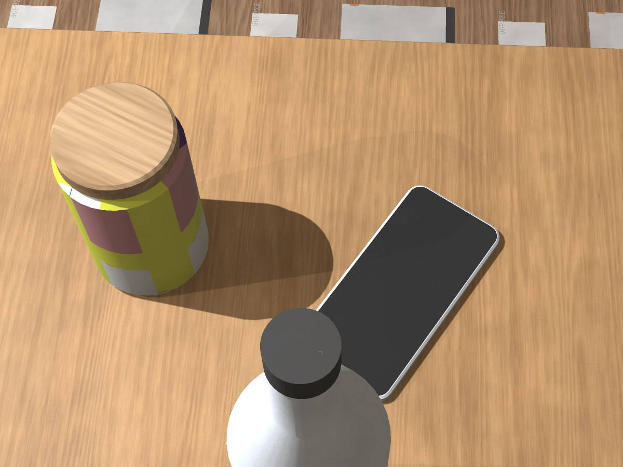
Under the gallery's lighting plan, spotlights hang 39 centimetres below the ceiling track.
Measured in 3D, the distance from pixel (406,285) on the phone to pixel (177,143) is 19.4 centimetres.
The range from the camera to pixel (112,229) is 64.8 centimetres.
